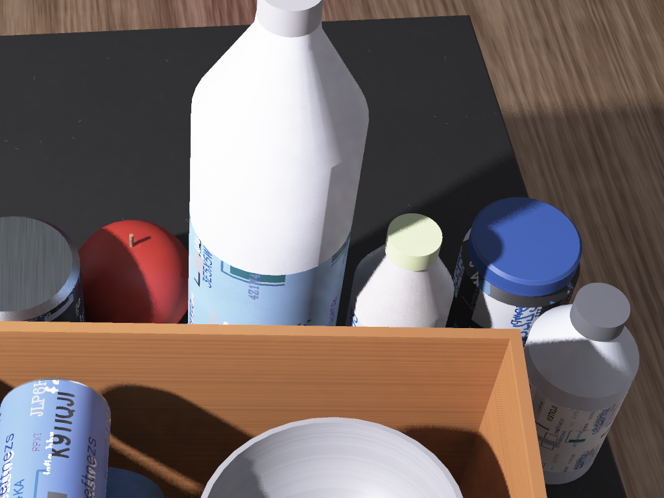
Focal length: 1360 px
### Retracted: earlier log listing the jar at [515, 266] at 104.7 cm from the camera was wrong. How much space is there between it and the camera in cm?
78.1

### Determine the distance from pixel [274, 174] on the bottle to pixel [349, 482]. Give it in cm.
16.1

